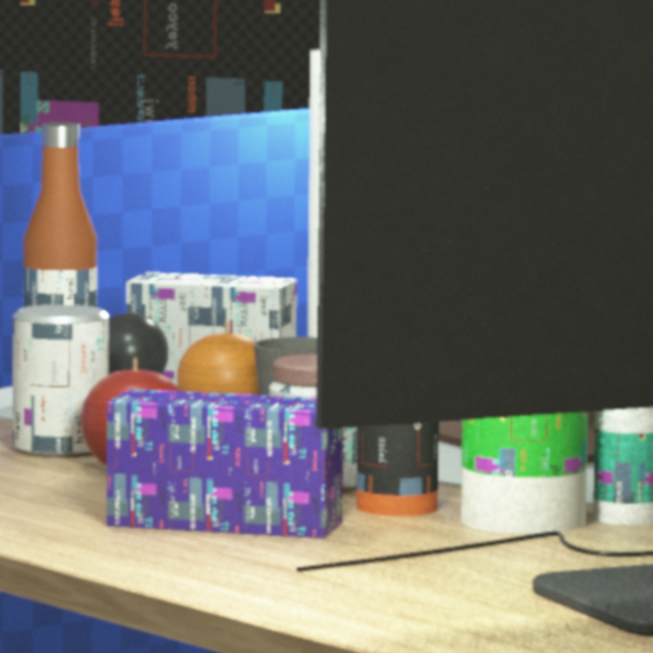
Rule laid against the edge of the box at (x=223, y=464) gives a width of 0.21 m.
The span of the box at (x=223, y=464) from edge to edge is 0.21 m.
